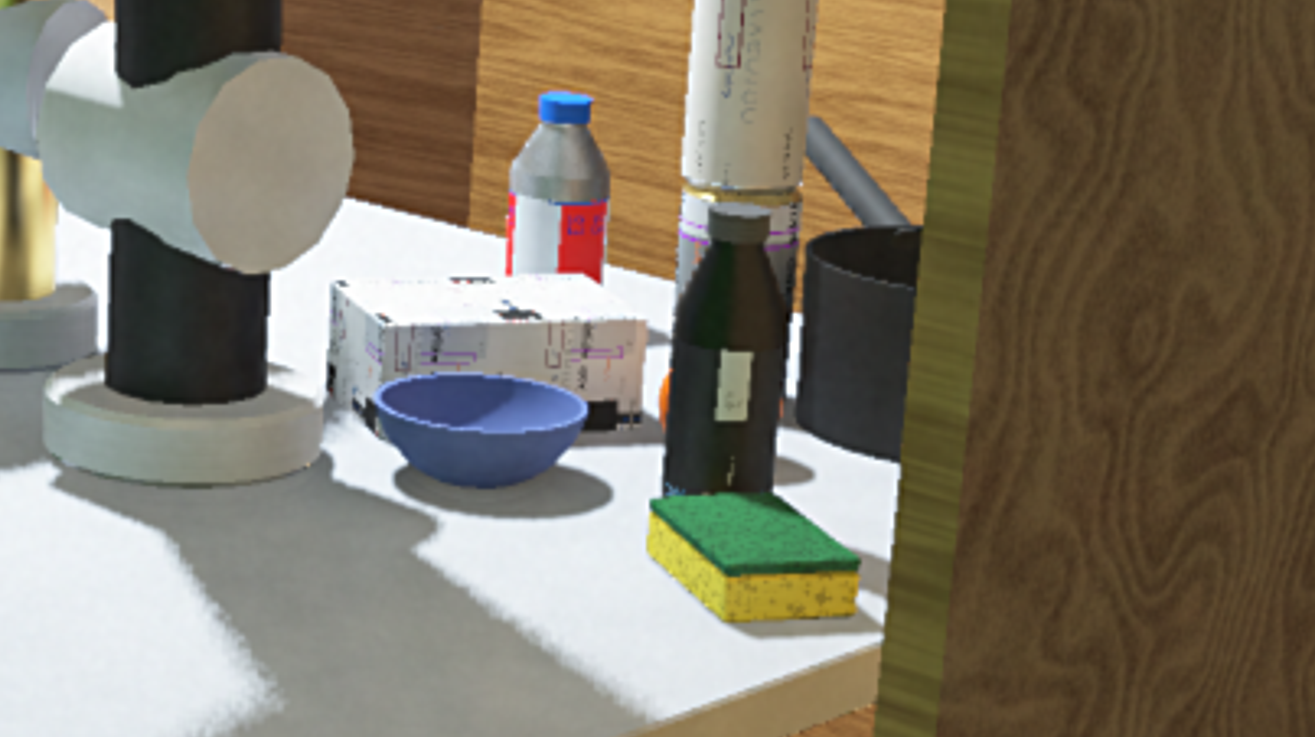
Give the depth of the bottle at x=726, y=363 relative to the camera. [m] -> about 1.56 meters
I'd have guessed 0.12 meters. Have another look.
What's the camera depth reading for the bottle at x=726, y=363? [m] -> about 1.56 meters
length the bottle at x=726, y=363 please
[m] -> about 0.14 meters
